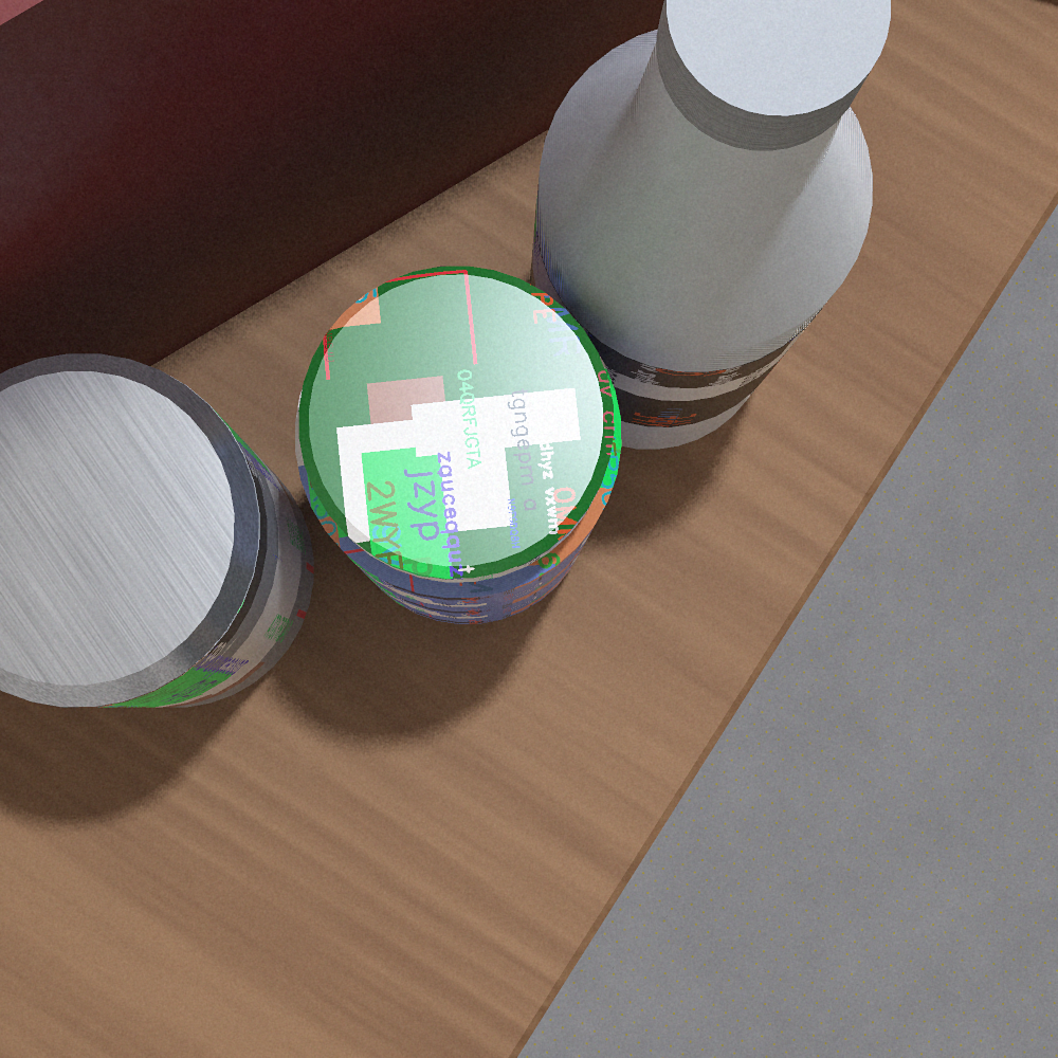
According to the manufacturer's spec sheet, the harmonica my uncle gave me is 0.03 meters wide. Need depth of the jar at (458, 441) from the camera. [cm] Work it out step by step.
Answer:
Real size ≈ 6.0 cm
Endpoints: (312, 359), (598, 518)
Size in pixels = √((598 − 312)² + (518 − 359)²) = 327 px
Focal length ≈ 2020 px
Depth = focal length × real size ÷ size in pixels = 2020 × 6.0 ÷ 327 = 37.1 cm
